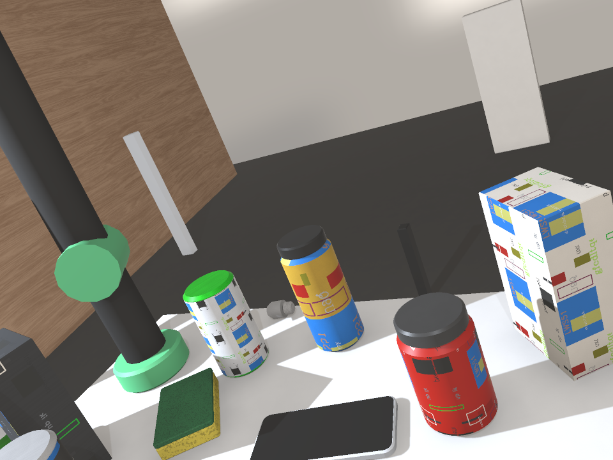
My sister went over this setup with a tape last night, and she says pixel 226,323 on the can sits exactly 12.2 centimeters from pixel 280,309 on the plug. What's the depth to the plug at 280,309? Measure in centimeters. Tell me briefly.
Depth: 71 centimeters.
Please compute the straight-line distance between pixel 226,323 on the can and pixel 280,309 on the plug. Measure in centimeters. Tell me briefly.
I get 12.2 centimeters.
